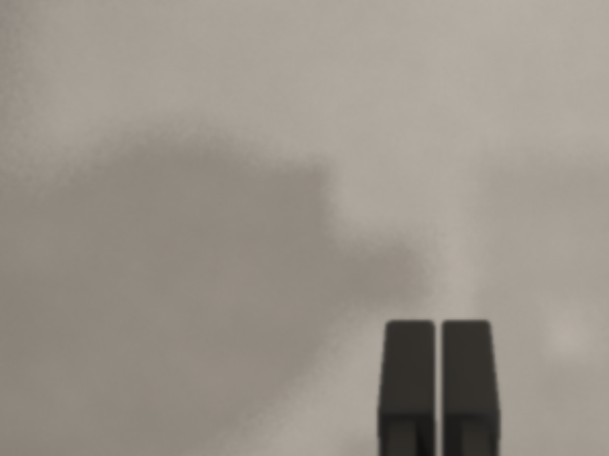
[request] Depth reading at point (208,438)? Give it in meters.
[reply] 0.293 m
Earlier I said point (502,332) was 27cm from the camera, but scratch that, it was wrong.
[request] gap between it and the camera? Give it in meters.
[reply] 0.274 m
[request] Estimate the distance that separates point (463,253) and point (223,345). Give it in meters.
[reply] 0.073 m
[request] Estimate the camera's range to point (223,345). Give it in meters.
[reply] 0.281 m
